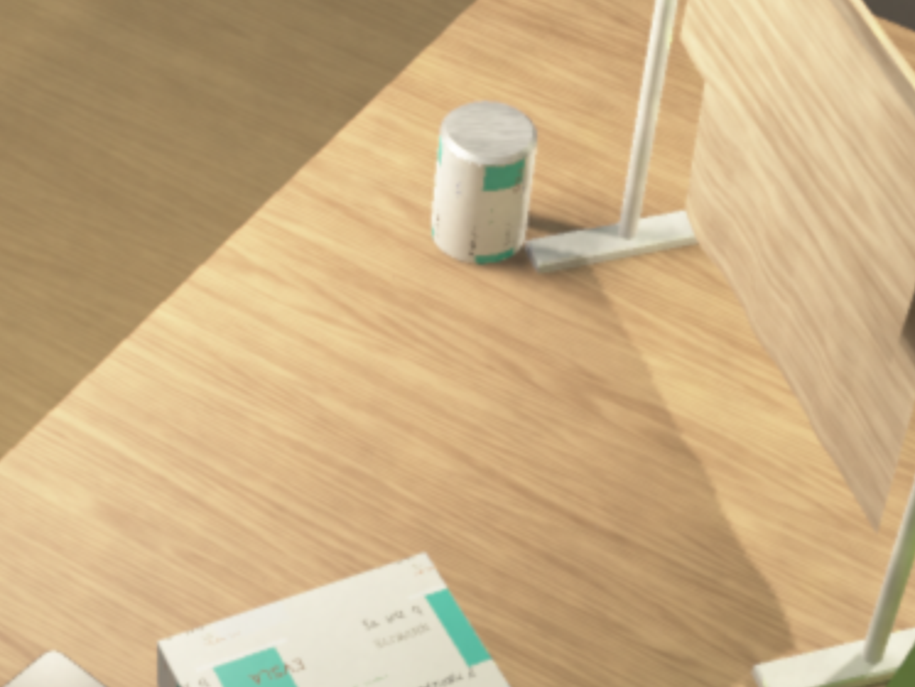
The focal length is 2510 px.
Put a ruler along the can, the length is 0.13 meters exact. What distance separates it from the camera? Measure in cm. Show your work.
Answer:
True size ≈ 13.0 cm (from the question)
Endpoints: (475, 264), (491, 102)
Size in the image = √((491 − 475)² + (264 − 102)²) = 163 px
Distance = focal length × true size ÷ size in the image = 2510 × 13.0 ÷ 163 = 200.2 cm
